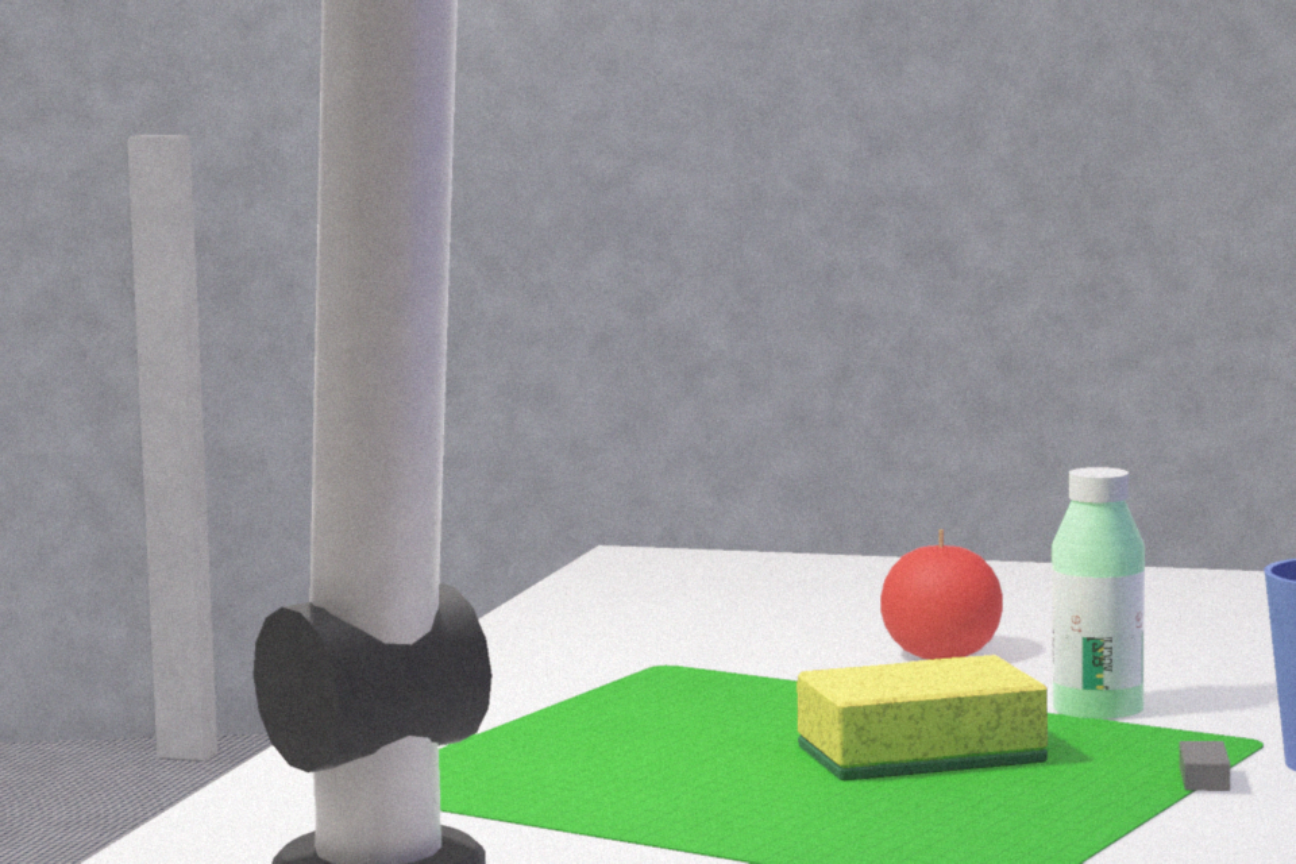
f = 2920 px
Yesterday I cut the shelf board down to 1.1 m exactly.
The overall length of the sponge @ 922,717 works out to 0.12 m.
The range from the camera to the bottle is 1.49 m.
